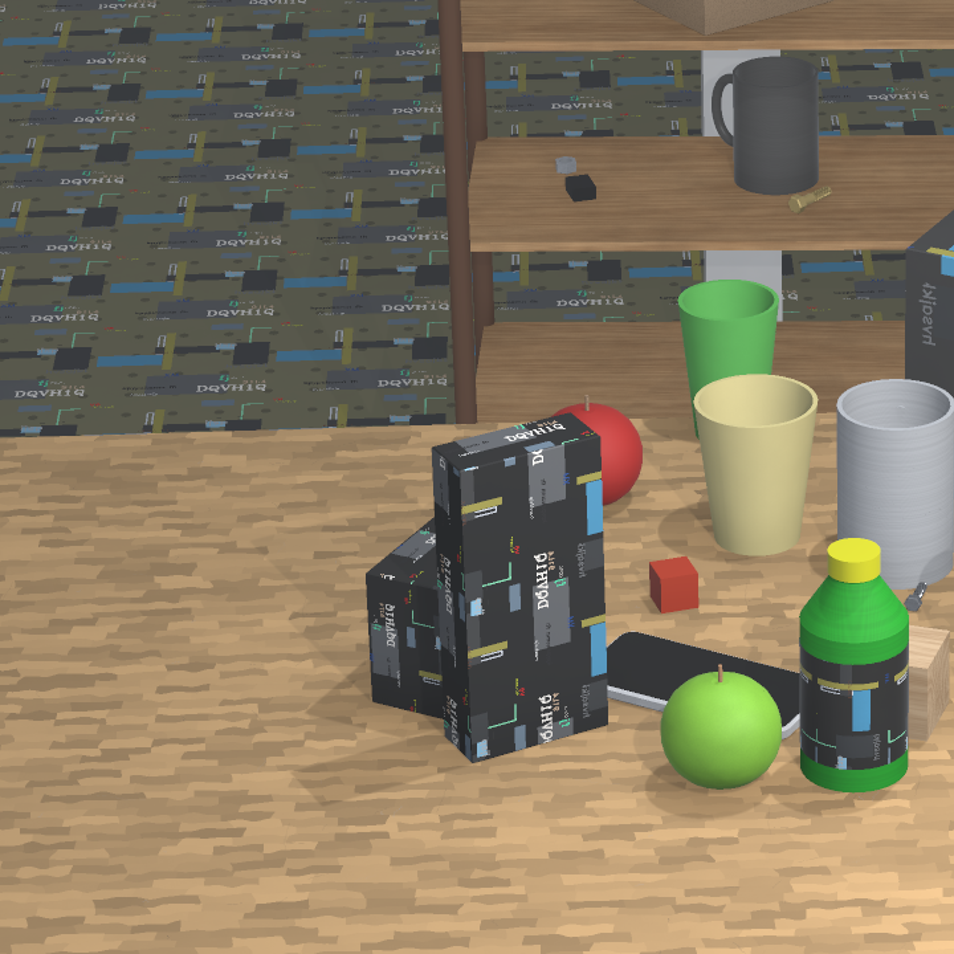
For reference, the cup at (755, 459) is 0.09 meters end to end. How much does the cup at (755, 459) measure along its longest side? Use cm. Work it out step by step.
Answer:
Physical size ≈ 9.0 cm (as stated)
Answer: 9.0 cm
